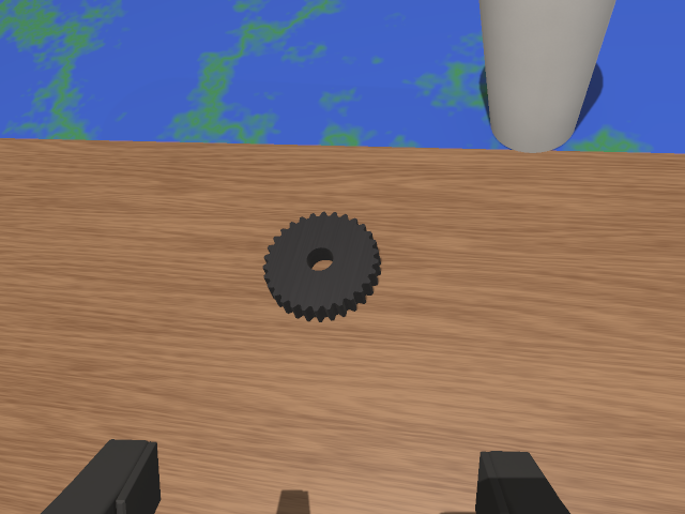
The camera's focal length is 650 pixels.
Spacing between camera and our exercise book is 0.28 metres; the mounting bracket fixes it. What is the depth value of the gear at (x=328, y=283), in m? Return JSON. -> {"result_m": 0.311}
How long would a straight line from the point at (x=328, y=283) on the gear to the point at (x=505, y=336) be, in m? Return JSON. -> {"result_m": 0.086}
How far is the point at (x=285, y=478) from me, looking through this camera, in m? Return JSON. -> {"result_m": 0.275}
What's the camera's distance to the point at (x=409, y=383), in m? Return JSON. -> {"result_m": 0.289}
